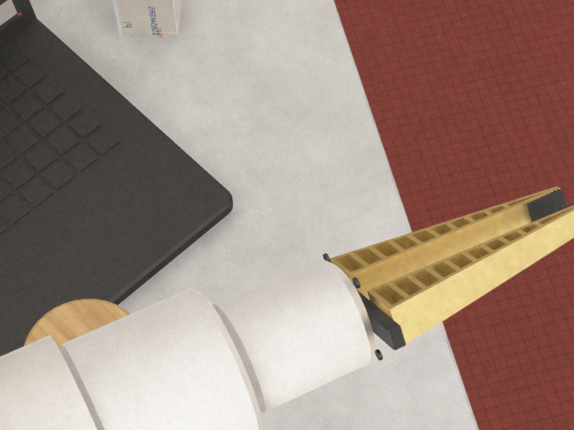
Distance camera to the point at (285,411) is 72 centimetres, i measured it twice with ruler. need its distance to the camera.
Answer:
72 centimetres
